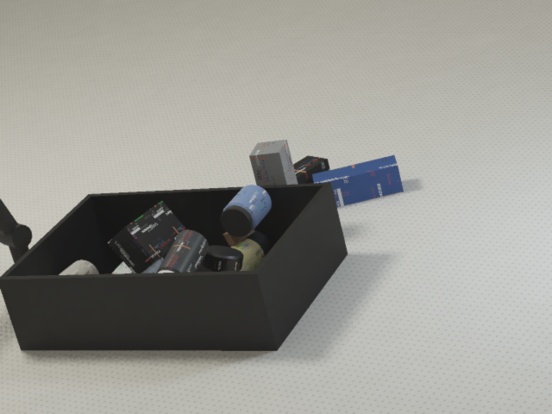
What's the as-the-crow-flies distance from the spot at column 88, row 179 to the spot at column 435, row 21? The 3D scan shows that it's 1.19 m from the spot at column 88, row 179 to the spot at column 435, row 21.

1.19 m

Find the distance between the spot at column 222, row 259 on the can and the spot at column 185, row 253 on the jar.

0.09 m

